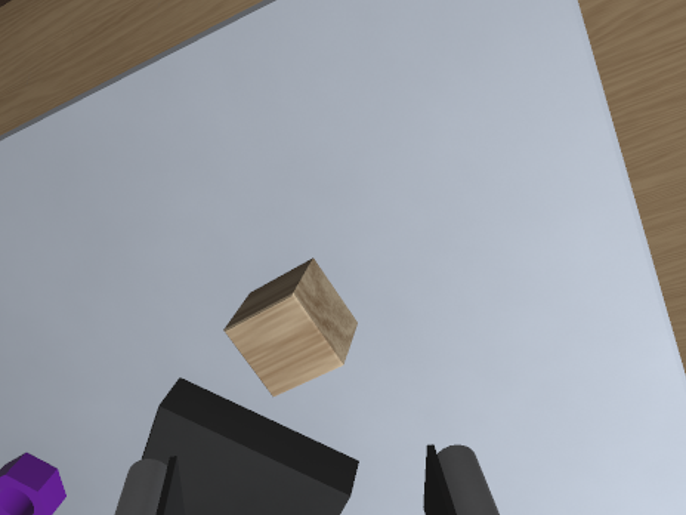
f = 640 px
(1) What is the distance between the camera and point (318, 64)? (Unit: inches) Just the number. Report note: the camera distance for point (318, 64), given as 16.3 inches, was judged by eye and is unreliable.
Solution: 8.5
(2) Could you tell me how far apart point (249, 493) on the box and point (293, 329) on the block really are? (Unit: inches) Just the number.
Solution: 3.6
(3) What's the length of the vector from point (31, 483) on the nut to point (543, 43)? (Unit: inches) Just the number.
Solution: 11.8
